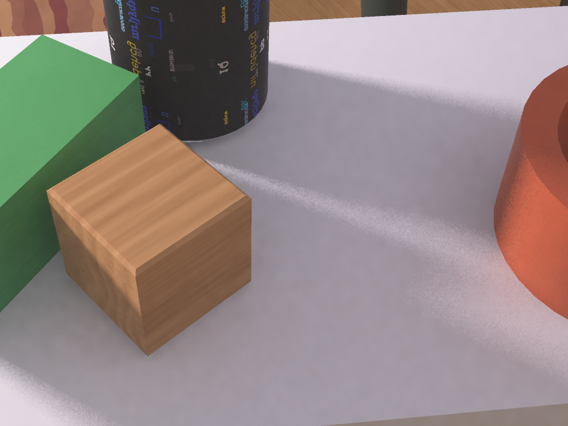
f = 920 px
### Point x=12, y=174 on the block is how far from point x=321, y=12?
2.62 m.

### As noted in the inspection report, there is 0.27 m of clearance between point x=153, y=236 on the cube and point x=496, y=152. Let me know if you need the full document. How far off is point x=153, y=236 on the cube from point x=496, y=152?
0.27 m.

